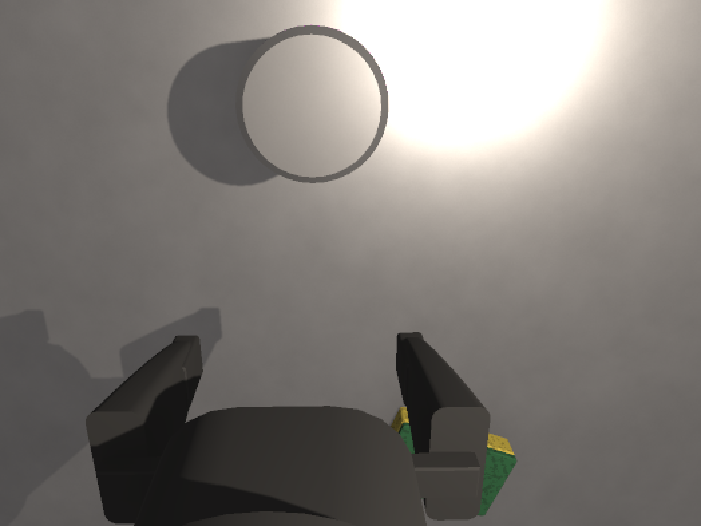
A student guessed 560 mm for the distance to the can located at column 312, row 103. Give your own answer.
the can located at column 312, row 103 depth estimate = 253 mm
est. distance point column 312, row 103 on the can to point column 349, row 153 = 30 mm
